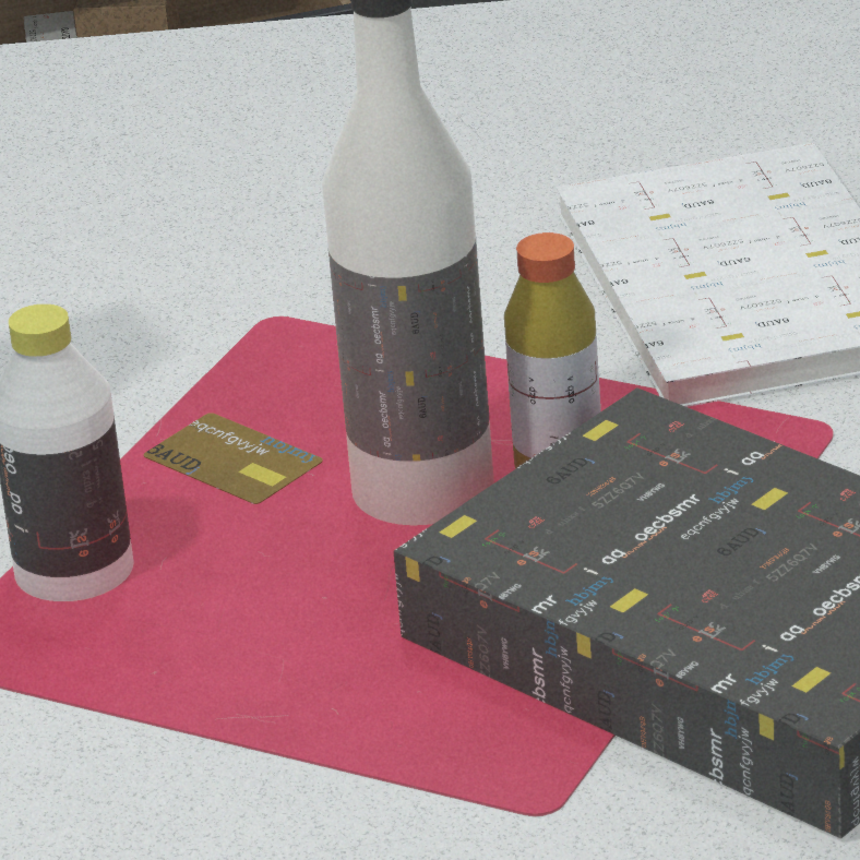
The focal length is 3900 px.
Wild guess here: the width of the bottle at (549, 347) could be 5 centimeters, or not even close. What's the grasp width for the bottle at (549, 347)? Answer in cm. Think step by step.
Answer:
Distance ≈ 204.3 cm
Edges: (507, 352), (596, 346)
Apparent size = √((596 − 507)² + (352 − 346)²) = 89 px
True size = distance × apparent size ÷ focal length = 204.3 × 89 ÷ 3900 = 4.7 cm
